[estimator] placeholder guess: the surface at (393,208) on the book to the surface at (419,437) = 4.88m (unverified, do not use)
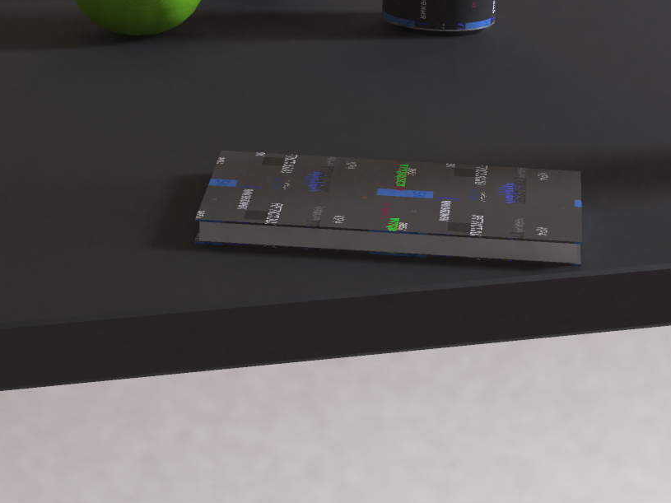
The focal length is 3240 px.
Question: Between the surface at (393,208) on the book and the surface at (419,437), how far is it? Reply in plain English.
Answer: The distance from the surface at (393,208) on the book to the surface at (419,437) is 2.33m.

